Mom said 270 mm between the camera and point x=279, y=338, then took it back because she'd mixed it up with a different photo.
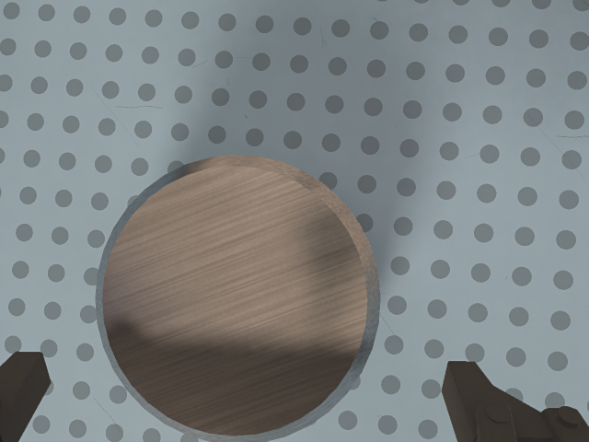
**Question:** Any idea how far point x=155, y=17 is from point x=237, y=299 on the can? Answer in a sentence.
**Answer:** I'd say 111 mm.

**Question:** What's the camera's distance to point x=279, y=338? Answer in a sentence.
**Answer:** It's 147 mm away.

